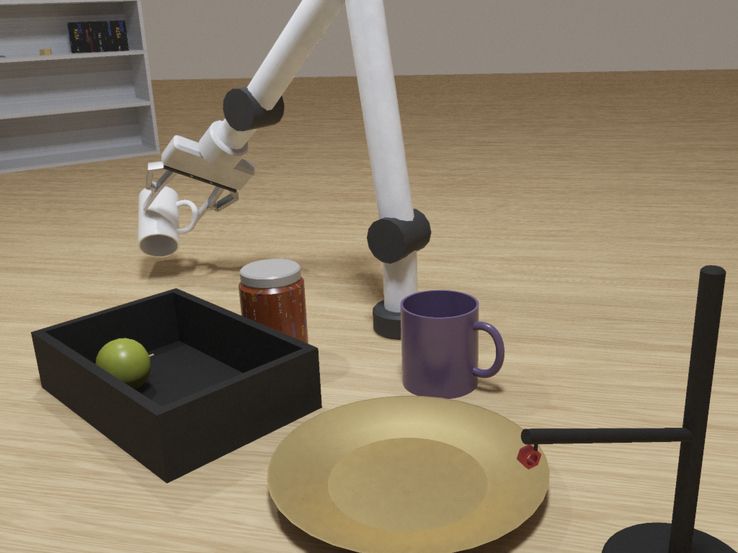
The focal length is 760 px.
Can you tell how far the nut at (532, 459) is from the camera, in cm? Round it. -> 48 cm
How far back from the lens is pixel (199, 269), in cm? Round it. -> 136 cm
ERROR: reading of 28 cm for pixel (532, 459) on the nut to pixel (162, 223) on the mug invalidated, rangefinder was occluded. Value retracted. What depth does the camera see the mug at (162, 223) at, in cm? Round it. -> 126 cm
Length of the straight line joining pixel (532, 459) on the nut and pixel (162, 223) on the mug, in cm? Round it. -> 92 cm
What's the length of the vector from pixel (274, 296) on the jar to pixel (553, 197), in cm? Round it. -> 102 cm
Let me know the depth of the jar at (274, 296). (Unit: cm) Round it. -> 93 cm
